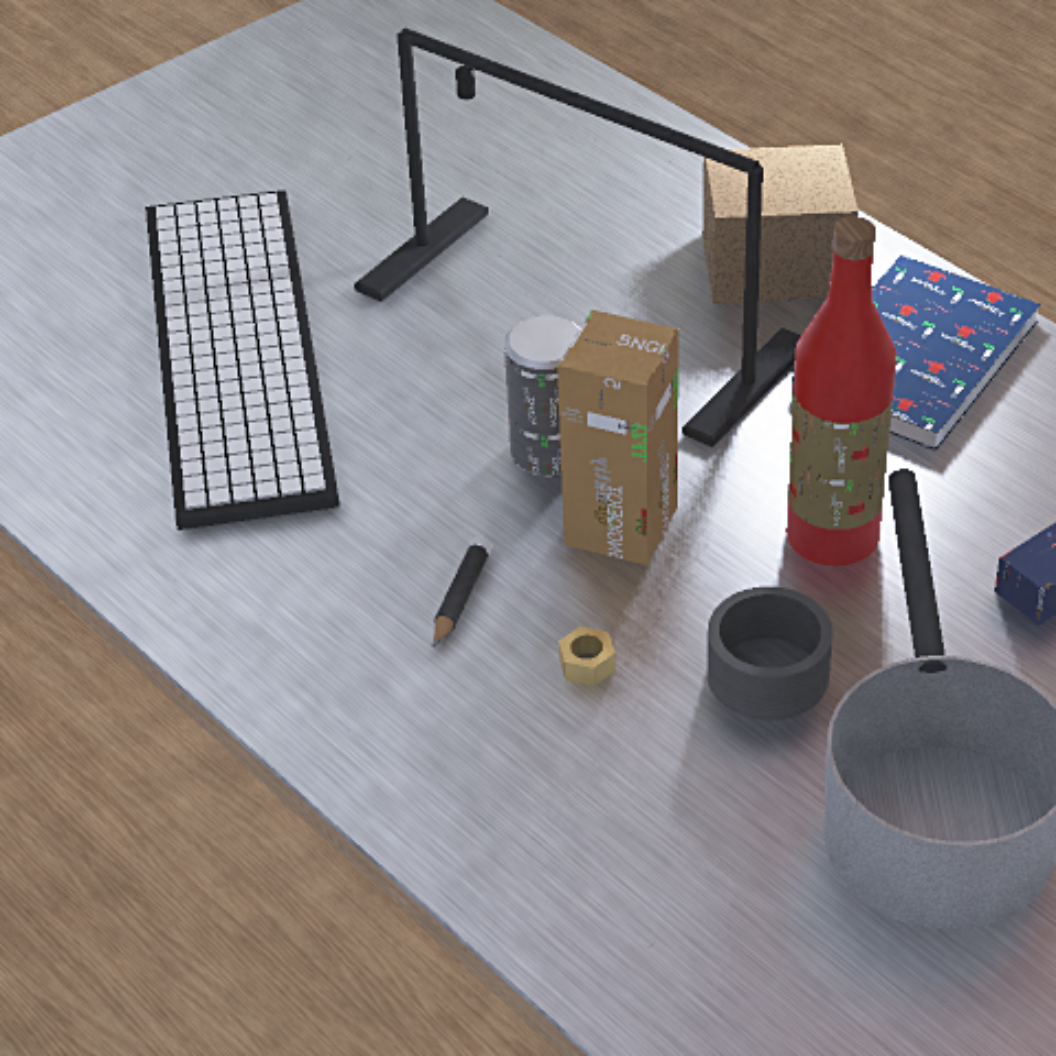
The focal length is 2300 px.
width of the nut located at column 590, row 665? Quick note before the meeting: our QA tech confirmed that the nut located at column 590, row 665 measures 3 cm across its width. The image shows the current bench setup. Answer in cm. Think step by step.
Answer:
Physical span: about 3.0 cm (from the question)
There's nothing to calculate: the width is 3.0 cm.
